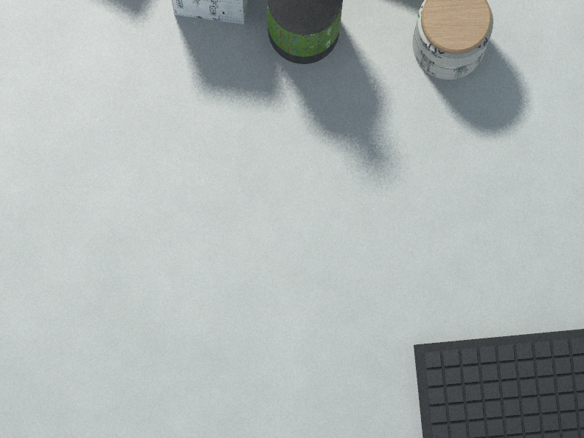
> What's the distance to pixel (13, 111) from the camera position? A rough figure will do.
Around 2.9 m.
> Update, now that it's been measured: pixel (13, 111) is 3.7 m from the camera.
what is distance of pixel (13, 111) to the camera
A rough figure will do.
3.7 m.
